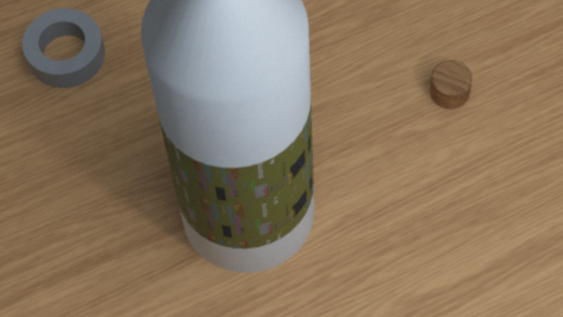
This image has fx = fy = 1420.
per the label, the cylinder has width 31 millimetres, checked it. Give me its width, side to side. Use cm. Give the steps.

Actual span ≈ 3.1 cm (as stated)
So the width is 3.1 cm.
